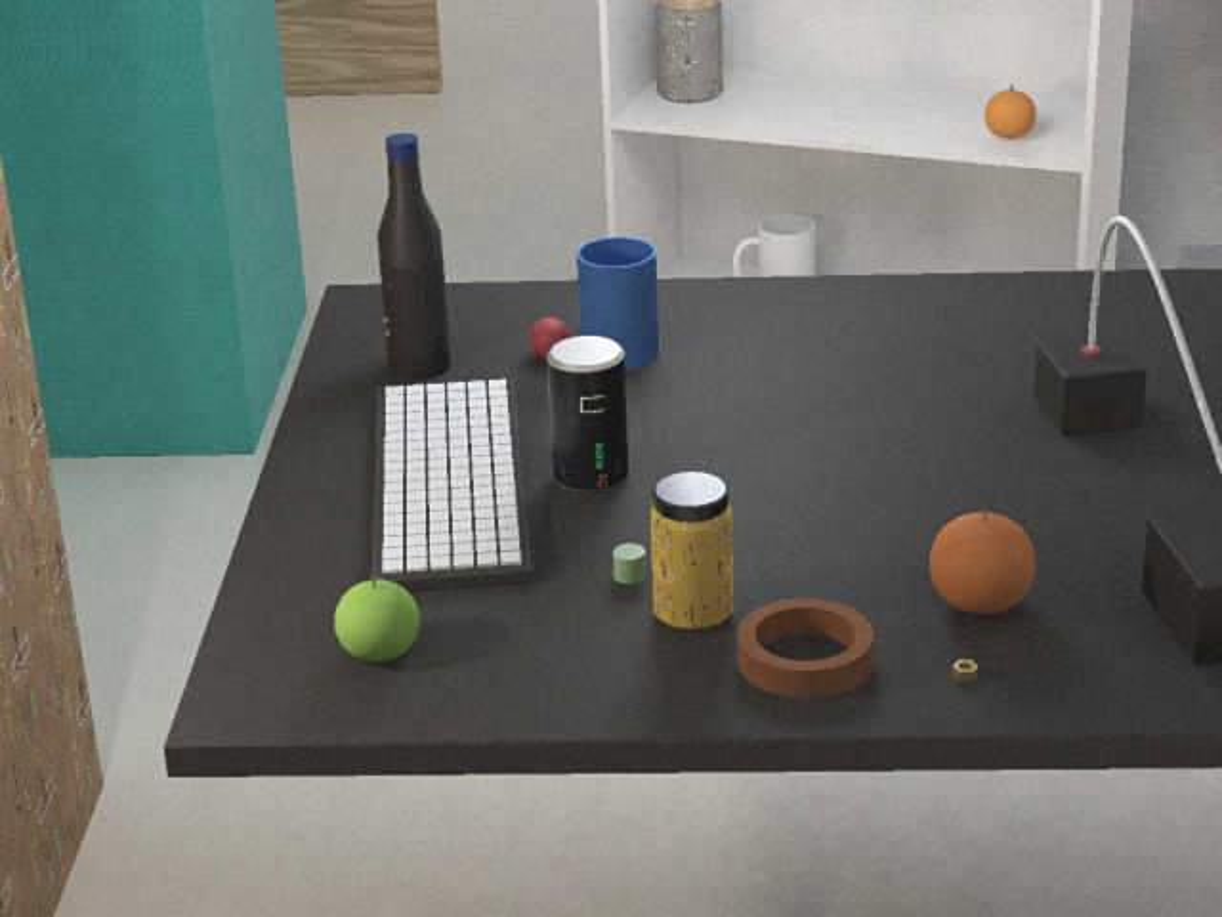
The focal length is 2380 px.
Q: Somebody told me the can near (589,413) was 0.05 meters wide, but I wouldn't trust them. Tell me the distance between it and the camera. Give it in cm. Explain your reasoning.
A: Physical size ~ 6.3 cm
Opposite edges: (551, 416), (626, 412)
Apparent size = sqrt((626 - 551)**2 + (416 - 412)**2) = 75 px
Distance = focal length * physical size / apparent size = 2380 * 6.3 / 75 = 199.9 cm
